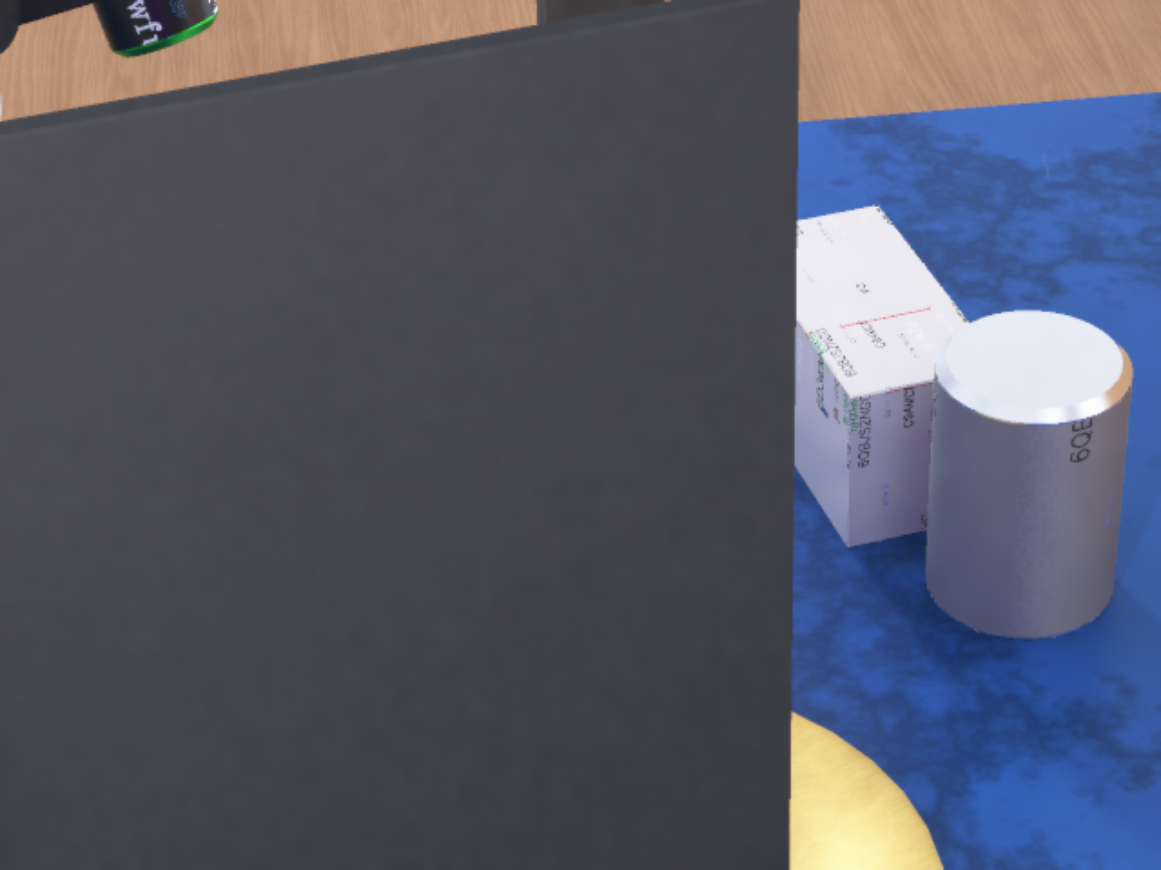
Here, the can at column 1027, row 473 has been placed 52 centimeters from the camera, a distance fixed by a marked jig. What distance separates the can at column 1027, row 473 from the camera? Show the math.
Distance from the camera = 52.0 cm (given)
Answer: 52.0 cm
